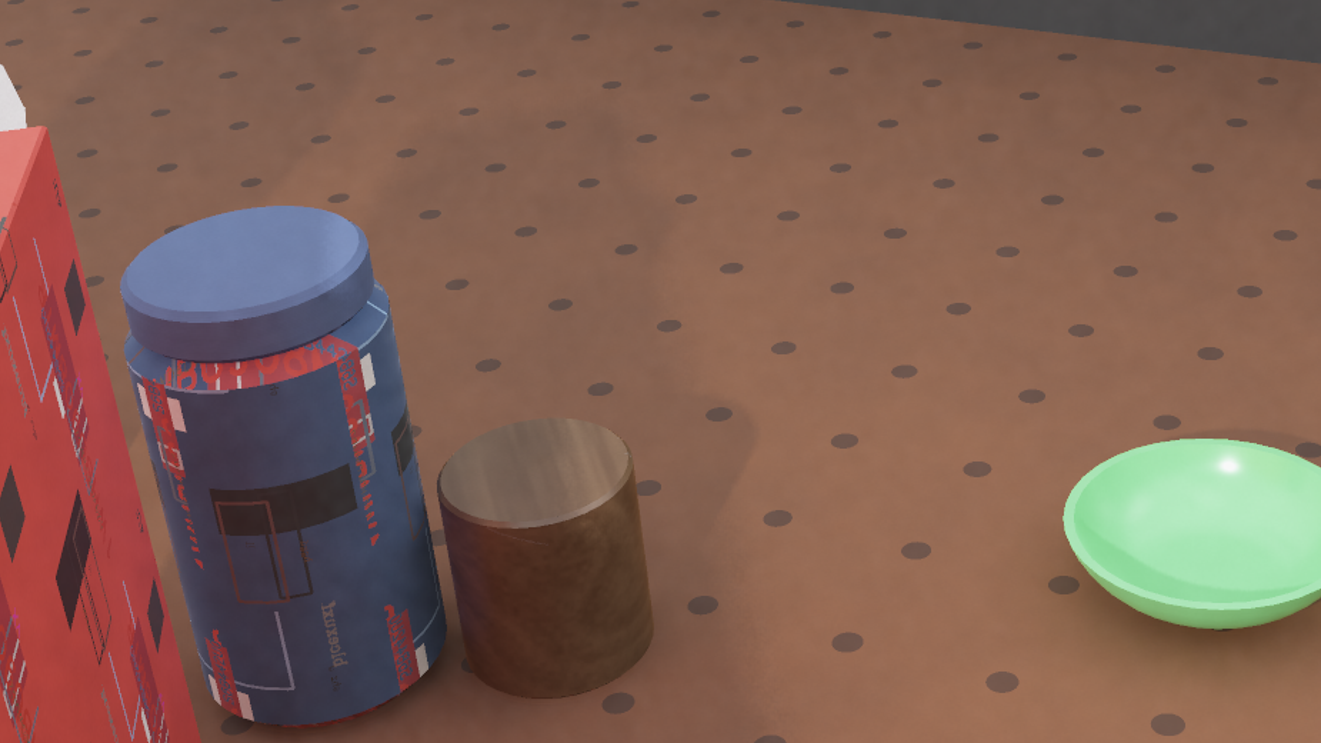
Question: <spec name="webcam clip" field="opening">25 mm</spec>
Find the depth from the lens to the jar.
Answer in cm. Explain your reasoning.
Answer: Actual span ≈ 14.2 cm
Edge pixels: (228, 213), (352, 717)
Span in pixels = √((352 − 228)² + (717 − 213)²) = 519 px
Focal length ≈ 2110 px
Depth = focal length × actual span / span in pixels = 2110 × 14.2 / 519 = 57.7 cm
